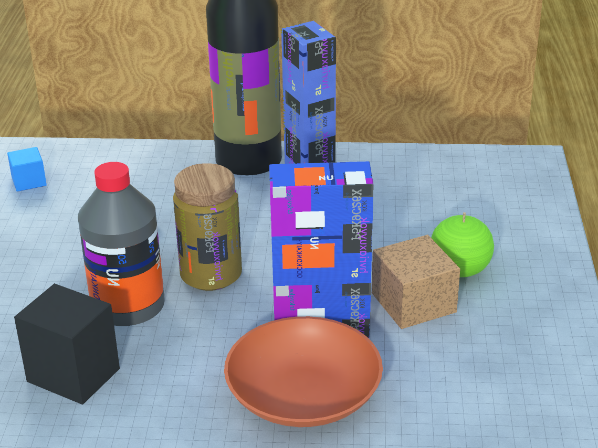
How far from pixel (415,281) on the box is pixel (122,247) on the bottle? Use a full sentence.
The segment joining pixel (122,247) on the bottle and pixel (415,281) on the box has a length of 26.4 cm.

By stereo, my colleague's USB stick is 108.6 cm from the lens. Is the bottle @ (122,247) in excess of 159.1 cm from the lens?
Nope

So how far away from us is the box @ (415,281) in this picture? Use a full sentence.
Measured from the camera, the box @ (415,281) is 104.7 cm away.

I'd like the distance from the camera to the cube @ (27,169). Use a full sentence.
Seen from the camera, the cube @ (27,169) lies at a depth of 126.6 cm.

